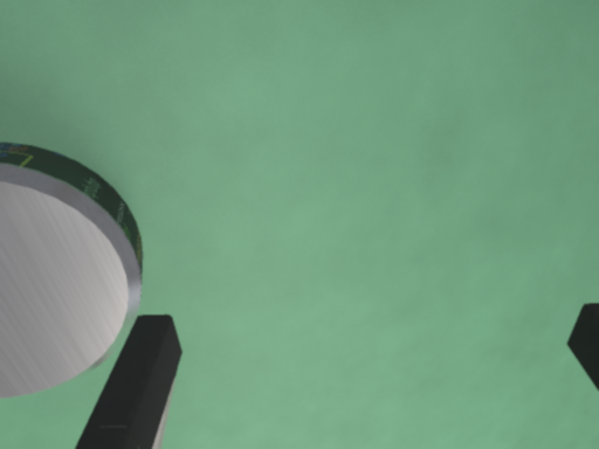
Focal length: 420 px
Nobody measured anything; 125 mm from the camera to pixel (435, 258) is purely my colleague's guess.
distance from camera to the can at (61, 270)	132 mm
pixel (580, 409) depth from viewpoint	332 mm
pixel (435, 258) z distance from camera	226 mm
